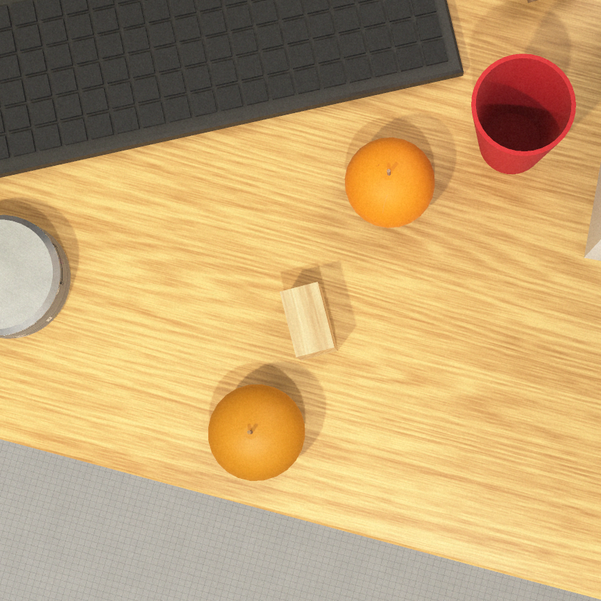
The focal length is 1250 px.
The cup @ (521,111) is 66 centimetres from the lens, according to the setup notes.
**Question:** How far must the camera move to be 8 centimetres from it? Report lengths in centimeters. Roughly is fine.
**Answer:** That comes to 58 centimetres.

